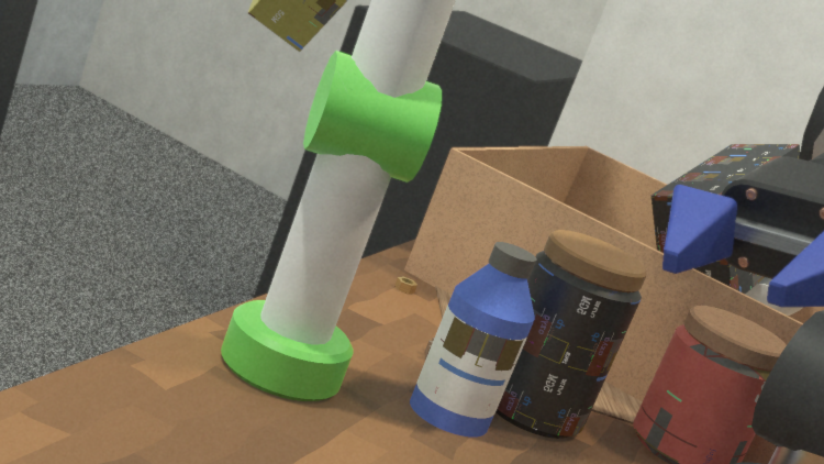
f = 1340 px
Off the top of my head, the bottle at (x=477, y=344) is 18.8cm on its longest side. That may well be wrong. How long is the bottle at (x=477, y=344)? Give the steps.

Distance from the camera ≈ 90.7 cm
Opposite edges: (443, 430), (517, 246)
Span in pixels = √((517 − 443)² + (430 − 246)²) = 198 px
Actual span = distance from the camera × span in pixels ÷ focal length = 90.7 × 198 ÷ 1340 = 13.4 cm
